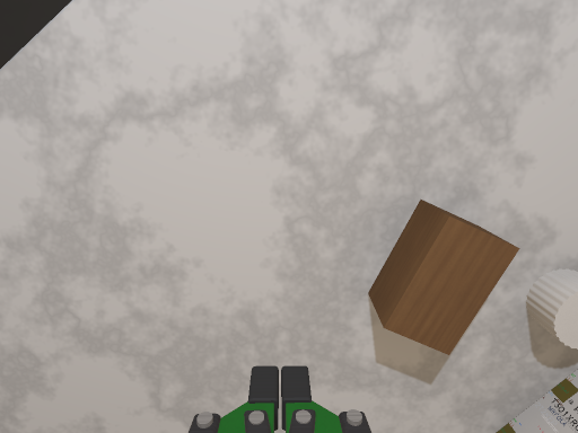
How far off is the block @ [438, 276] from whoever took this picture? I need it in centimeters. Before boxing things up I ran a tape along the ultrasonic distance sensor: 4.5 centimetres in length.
I'd say 18 centimetres.
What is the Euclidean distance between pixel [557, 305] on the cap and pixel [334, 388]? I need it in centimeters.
roughly 14.7 centimetres
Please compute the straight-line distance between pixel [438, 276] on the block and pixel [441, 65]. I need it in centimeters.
Roughly 11.4 centimetres in a straight line.
